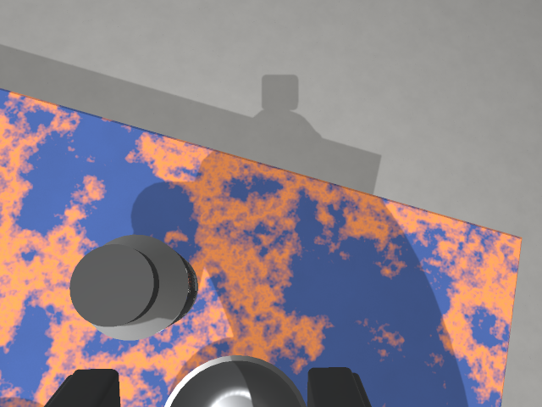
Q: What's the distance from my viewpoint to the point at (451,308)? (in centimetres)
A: 28.6
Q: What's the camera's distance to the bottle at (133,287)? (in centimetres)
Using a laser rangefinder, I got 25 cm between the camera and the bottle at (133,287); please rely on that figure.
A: 25
